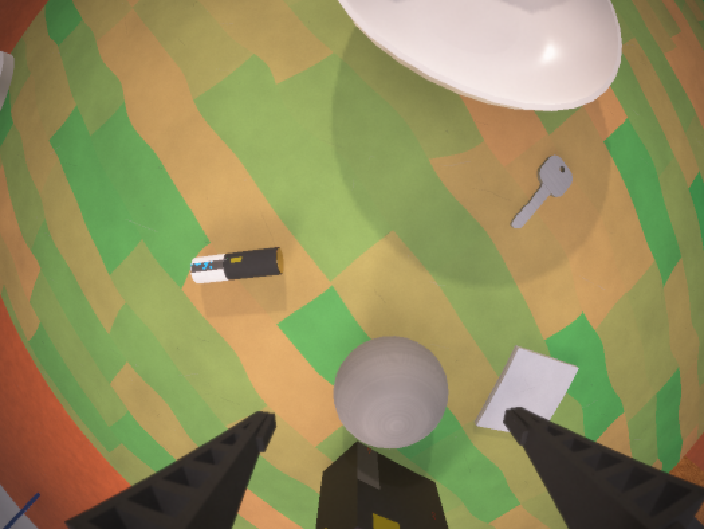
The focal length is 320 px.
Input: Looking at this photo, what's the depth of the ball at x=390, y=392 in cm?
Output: 12 cm
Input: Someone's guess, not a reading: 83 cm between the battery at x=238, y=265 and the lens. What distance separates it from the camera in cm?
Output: 15 cm
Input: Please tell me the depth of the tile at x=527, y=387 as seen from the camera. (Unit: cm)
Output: 17 cm
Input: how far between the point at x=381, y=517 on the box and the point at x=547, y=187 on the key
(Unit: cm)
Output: 20 cm
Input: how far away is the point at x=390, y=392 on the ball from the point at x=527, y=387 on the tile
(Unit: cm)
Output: 11 cm
